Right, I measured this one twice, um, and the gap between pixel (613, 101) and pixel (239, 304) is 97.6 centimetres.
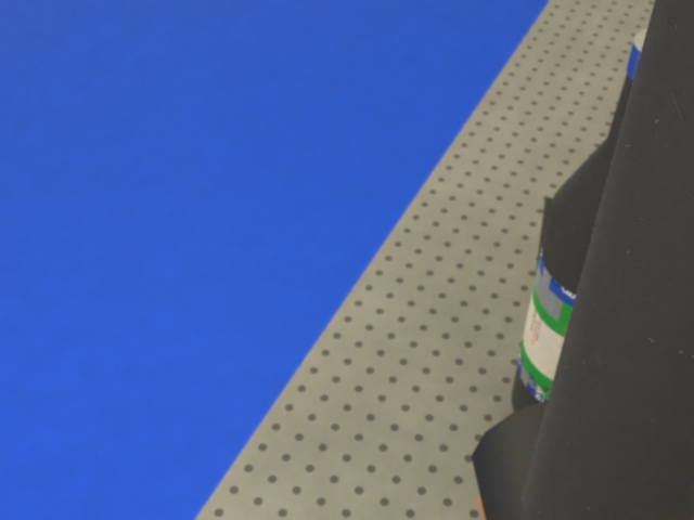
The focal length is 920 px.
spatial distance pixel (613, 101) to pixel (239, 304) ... 97.6 centimetres
